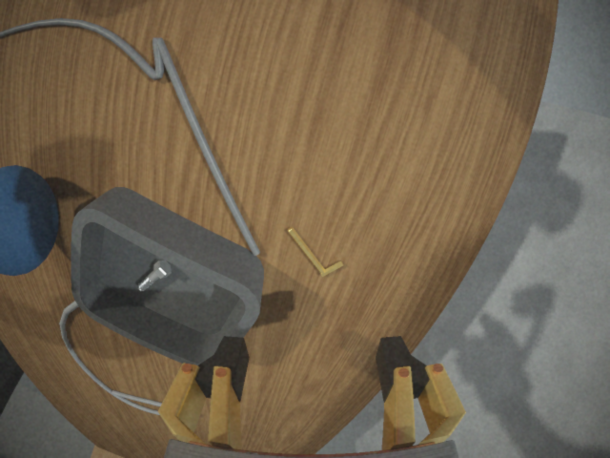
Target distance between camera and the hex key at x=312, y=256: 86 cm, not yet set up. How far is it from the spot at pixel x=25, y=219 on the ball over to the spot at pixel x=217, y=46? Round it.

13 cm.

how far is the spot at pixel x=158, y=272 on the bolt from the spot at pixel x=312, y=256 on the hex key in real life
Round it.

9 cm.

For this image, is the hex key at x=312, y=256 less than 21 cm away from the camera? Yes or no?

Yes.

